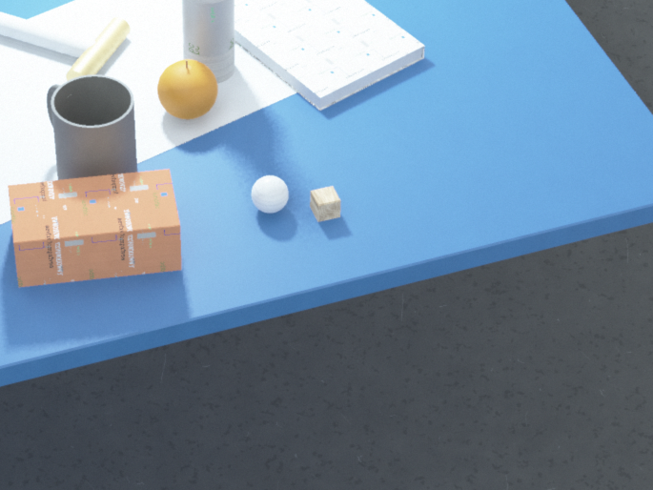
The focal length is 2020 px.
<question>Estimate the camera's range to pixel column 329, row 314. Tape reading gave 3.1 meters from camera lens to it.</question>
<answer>That's 3.1 meters.</answer>
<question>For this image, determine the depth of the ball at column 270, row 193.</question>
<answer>The depth is 2.16 meters.</answer>
